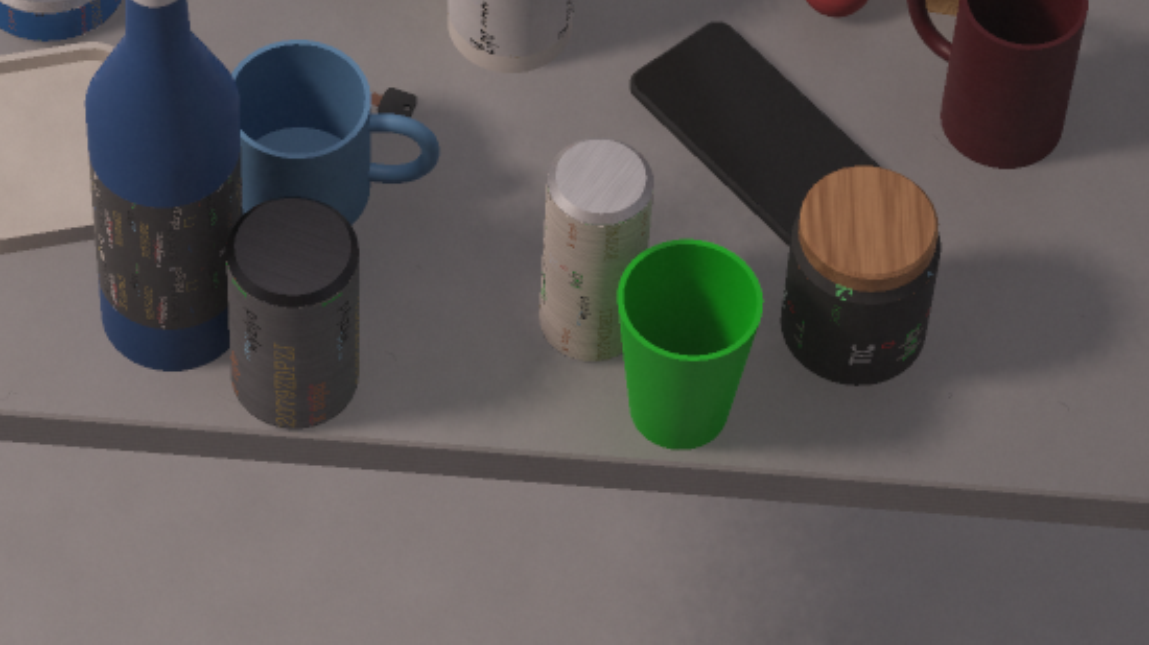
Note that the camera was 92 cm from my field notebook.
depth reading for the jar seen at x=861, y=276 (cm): 229
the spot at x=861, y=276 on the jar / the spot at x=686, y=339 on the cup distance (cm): 11
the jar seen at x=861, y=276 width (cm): 7
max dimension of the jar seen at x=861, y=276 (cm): 12
